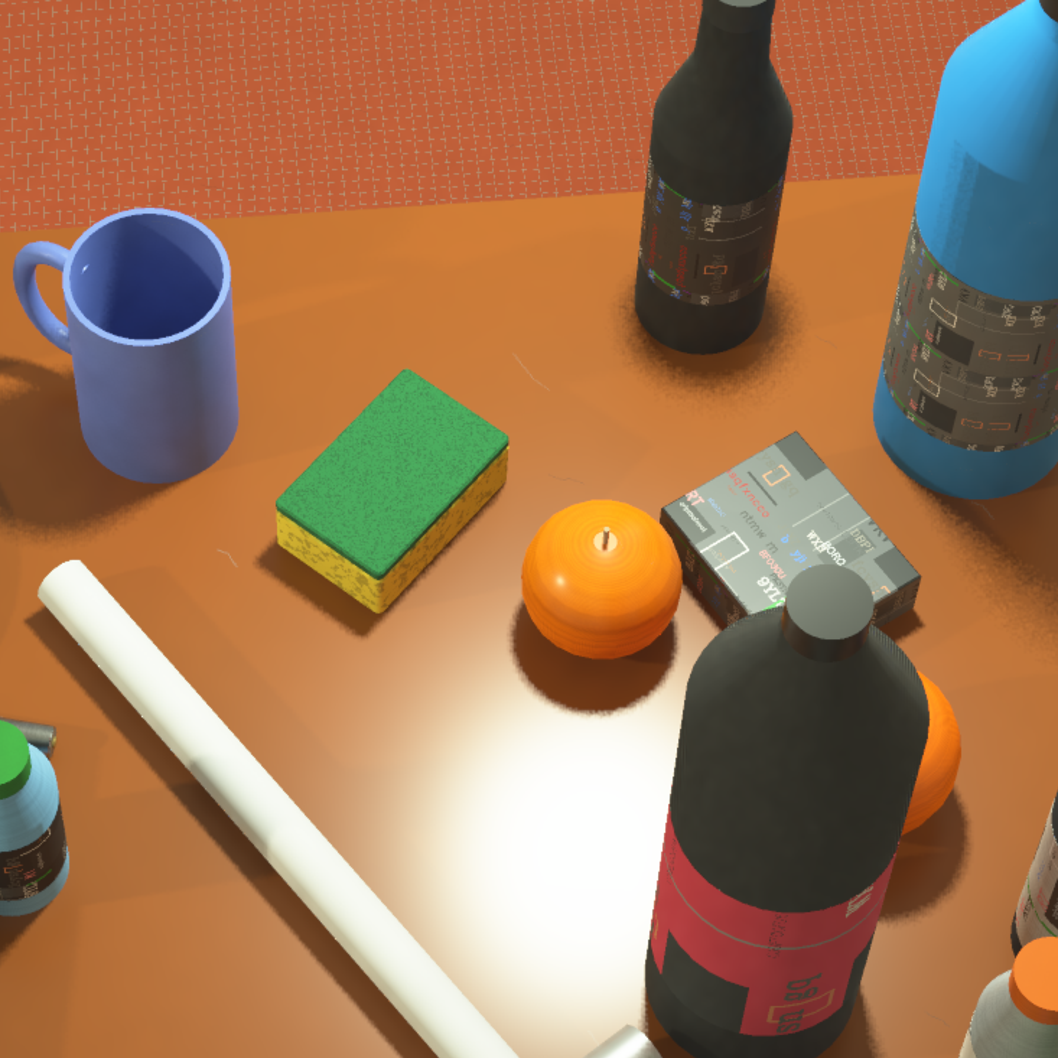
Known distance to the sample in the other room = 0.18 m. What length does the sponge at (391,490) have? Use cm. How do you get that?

Depth ≈ 161.8 cm
Opposite edges: (316, 570), (468, 408)
Apparent size = √((468 - 316)² + (570 - 408)²) = 222 px
Focal length ≈ 3660 px
Real size = depth · apparent size / focal length = 161.8 · 222 / 3660 = 9.8 cm
